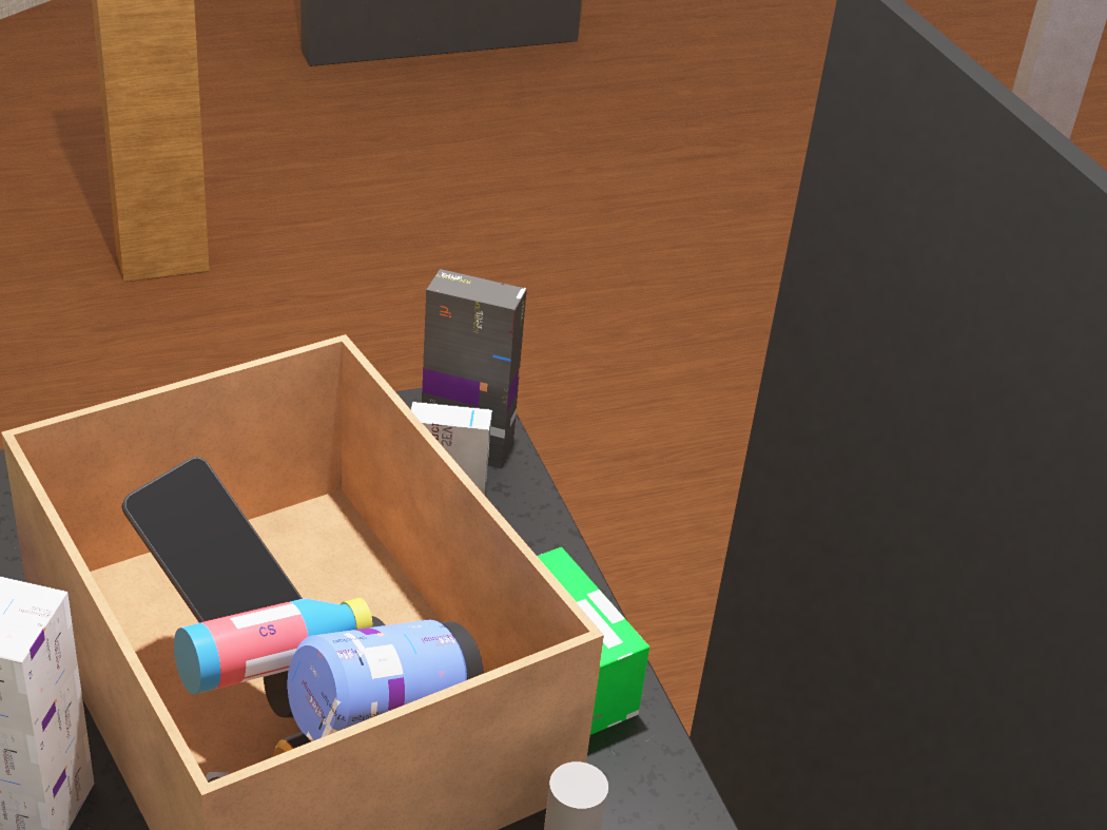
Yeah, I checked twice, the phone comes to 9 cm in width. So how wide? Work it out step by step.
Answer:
Physical size = 9.0 cm (as stated)
Answer: 9.0 cm
